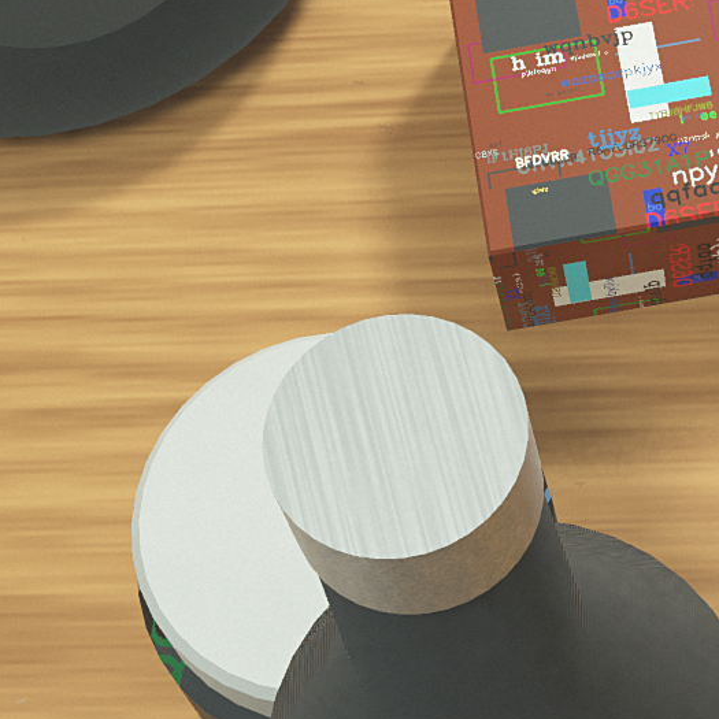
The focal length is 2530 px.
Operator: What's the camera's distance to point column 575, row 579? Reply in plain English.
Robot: 34 centimetres.
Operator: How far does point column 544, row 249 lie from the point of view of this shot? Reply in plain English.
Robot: I'd estimate 59 centimetres.
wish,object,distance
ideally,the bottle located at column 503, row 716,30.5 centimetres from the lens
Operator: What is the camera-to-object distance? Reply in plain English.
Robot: The camera is 32.3 centimetres from the bottle located at column 503, row 716.
